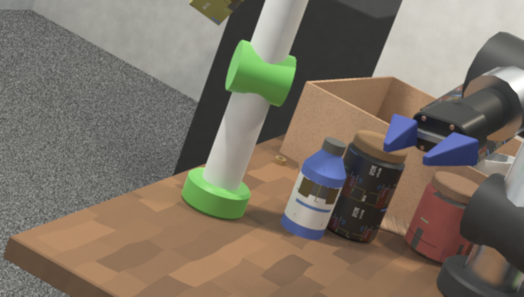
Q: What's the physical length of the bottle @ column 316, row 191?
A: I'd put the bottle @ column 316, row 191 at 0.4 feet.
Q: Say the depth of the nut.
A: The nut sits about 5.8 feet away.
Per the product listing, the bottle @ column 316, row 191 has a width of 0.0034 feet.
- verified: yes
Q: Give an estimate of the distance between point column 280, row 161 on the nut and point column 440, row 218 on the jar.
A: It's about 0.9 feet.
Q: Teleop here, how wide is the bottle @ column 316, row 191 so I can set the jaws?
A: It looks closer to 0.2 feet, so I'd double-check that 0.0034 feet.
